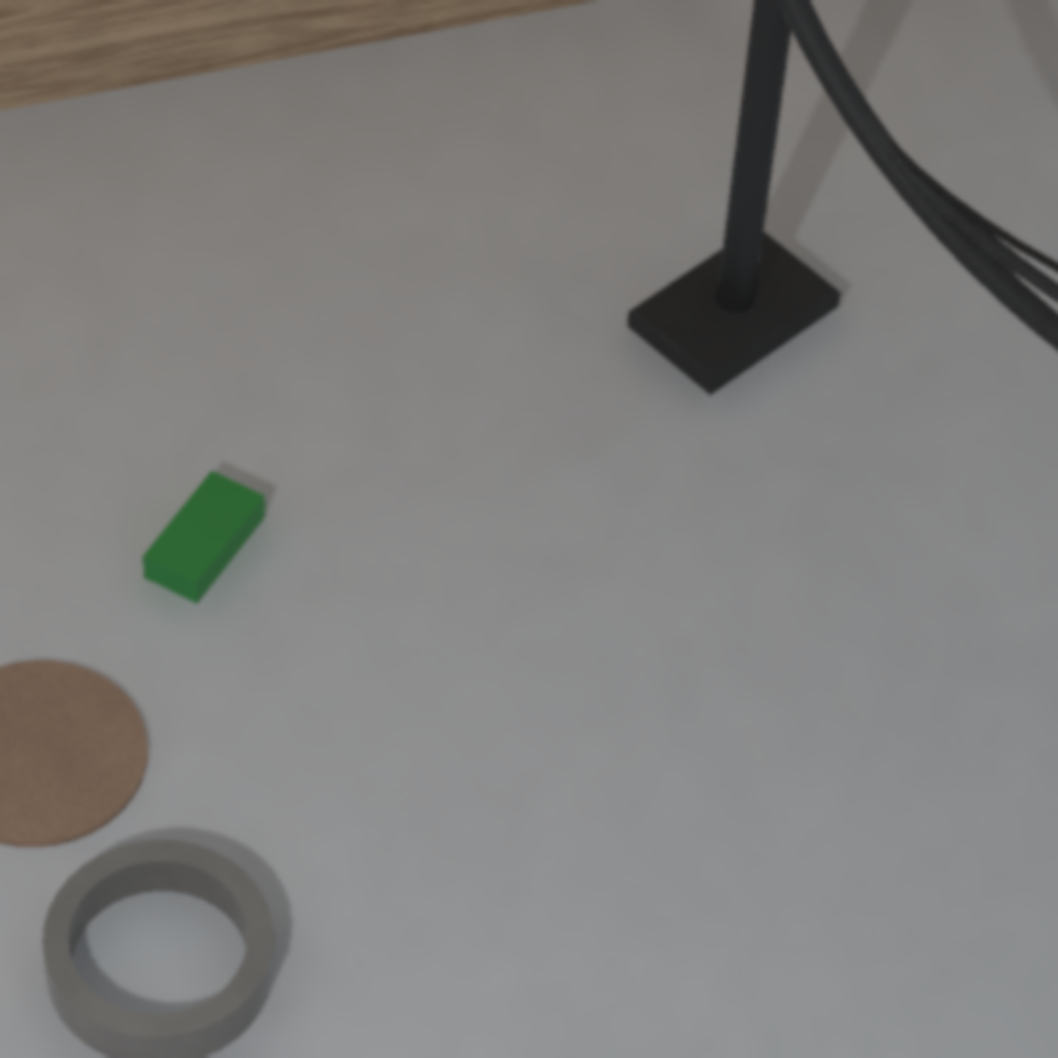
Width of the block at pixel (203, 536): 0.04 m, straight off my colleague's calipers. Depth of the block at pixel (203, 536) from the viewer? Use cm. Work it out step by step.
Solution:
Real size ~ 4.0 cm (as stated)
Opposite edges: (177, 514), (232, 558)
Size in the image = sqrt((232 - 177)**2 + (558 - 514)**2) = 70 px
Focal length ~ 3730 px
Depth = focal length * real size / size in the image = 3730 * 4.0 / 70 = 213.1 cm
